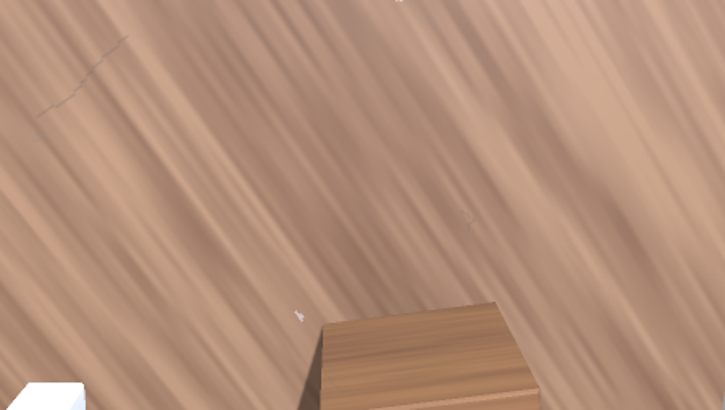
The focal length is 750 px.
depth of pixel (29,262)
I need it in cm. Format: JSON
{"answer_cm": 11.1}
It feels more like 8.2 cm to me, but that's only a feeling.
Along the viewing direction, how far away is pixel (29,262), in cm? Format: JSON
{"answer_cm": 11.1}
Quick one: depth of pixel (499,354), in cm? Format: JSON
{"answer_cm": 9.9}
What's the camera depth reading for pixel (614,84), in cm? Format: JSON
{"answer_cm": 10.7}
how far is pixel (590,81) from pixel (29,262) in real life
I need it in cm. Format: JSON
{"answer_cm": 8.6}
